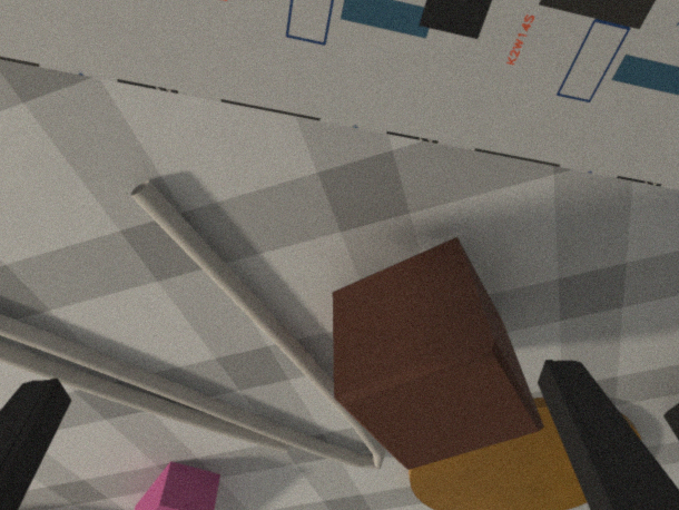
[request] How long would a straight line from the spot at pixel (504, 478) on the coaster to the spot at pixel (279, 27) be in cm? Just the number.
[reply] 19.8
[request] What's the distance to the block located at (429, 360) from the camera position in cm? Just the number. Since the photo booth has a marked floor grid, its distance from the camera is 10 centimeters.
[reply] 10
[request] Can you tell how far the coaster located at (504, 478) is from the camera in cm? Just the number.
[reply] 19.8
